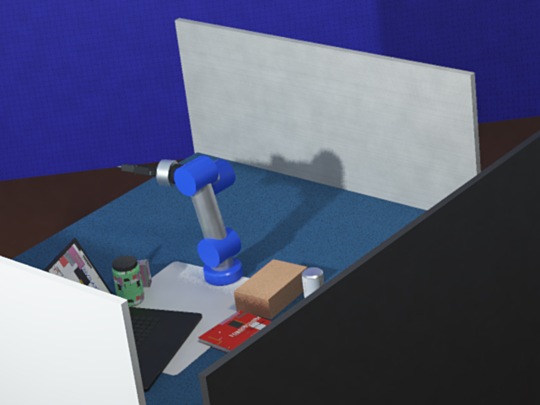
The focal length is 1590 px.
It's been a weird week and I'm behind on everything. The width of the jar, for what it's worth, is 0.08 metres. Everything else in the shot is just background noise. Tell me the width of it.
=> 0.08 metres
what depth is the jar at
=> ~4.87 metres
